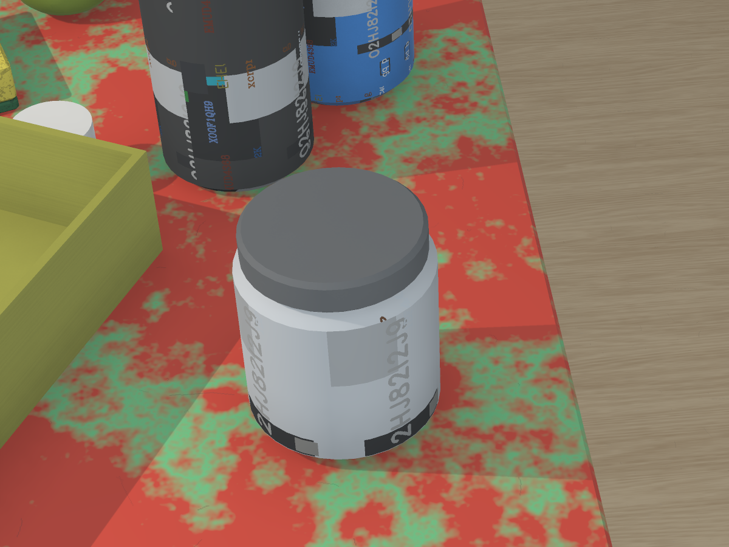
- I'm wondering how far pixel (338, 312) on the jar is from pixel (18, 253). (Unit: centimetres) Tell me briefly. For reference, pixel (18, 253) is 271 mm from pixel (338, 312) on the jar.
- 27.1 cm, going by the figure you gave.
